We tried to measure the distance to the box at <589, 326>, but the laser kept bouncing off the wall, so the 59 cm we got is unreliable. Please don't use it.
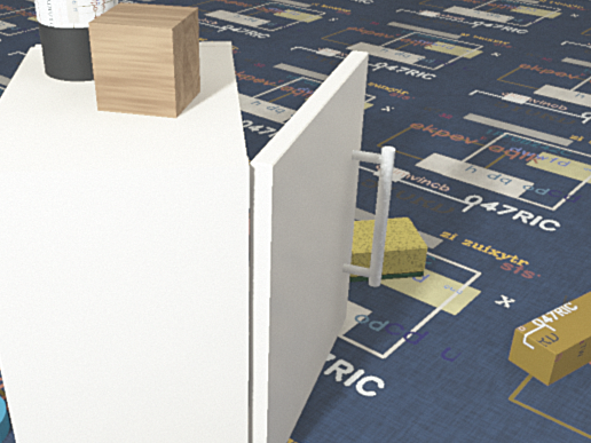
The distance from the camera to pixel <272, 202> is 47.2 cm.
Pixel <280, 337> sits 54.9 cm from the camera.
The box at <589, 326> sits 73.3 cm from the camera.
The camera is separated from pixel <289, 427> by 63 cm.
